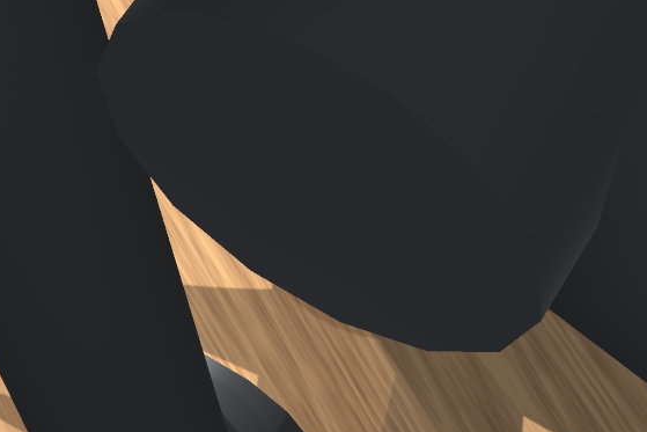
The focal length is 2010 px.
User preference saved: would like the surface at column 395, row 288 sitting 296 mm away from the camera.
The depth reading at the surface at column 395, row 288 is 258 mm.
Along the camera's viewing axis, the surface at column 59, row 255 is 412 mm out.
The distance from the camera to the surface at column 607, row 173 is 244 mm.
